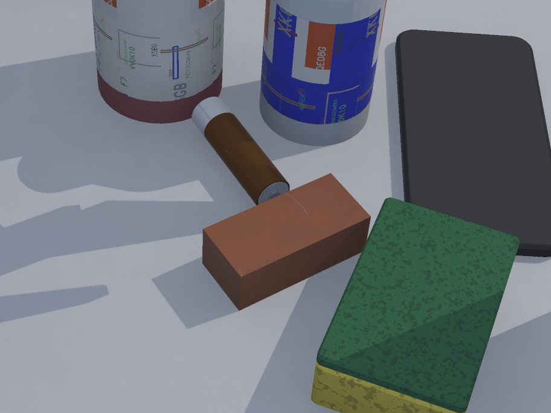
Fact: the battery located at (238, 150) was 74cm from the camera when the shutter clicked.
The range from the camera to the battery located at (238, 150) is 74cm.
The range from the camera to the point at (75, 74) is 81.4cm.
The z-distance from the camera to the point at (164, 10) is 71.7cm.
